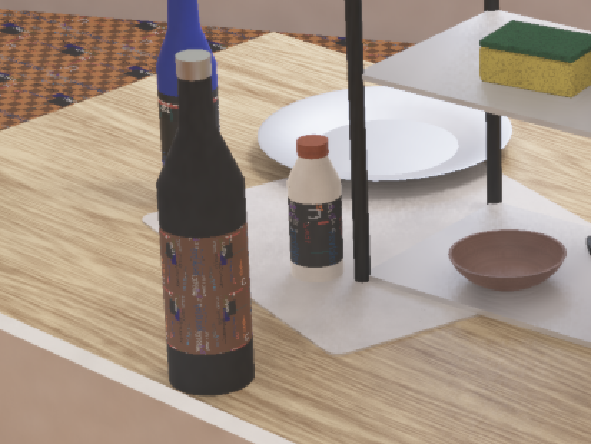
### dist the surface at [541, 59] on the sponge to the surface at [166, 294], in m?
0.39

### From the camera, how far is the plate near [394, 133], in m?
3.09

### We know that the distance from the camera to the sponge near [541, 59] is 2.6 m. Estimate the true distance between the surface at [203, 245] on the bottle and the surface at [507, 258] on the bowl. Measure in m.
0.38

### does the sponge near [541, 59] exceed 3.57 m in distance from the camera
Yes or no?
No.

